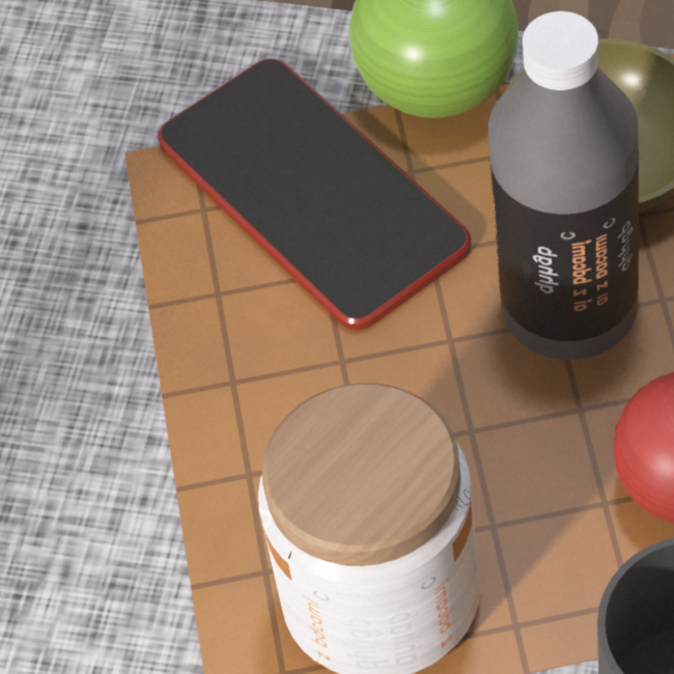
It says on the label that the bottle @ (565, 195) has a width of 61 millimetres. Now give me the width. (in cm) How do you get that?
True span = 6.1 cm, as given
No estimate is needed, so the answer is 6.1 cm.
